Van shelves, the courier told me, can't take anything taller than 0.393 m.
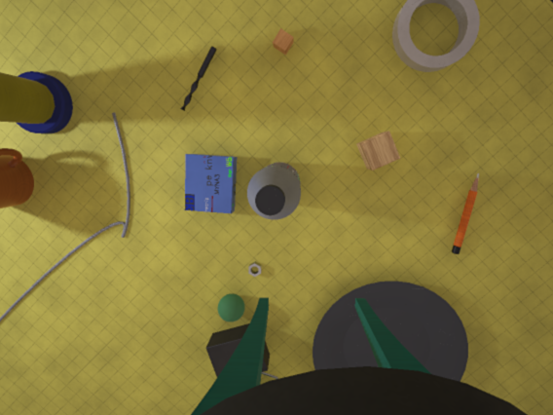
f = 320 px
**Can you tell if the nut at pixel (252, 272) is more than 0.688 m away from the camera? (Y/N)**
N

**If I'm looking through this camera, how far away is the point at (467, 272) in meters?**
0.495 m

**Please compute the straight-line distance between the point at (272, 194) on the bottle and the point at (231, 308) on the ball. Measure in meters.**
0.248 m

